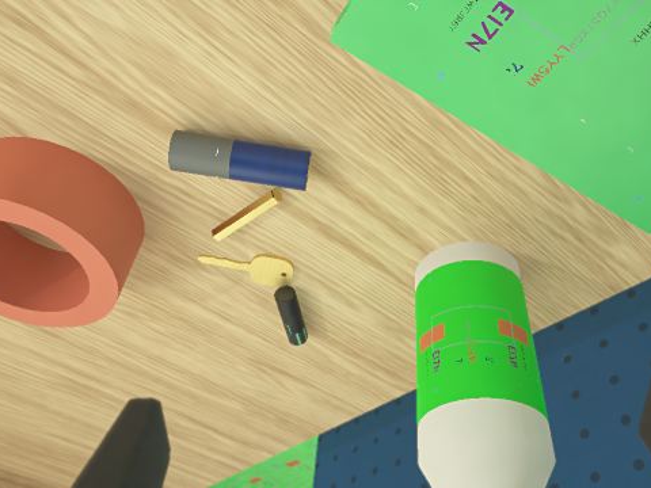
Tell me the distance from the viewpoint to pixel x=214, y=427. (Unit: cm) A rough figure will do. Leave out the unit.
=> 55
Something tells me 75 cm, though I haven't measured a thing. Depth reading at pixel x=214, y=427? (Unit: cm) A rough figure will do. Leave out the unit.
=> 55
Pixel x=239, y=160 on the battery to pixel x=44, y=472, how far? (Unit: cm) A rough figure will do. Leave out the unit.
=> 55
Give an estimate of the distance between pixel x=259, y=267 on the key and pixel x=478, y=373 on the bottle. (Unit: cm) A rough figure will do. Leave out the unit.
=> 16
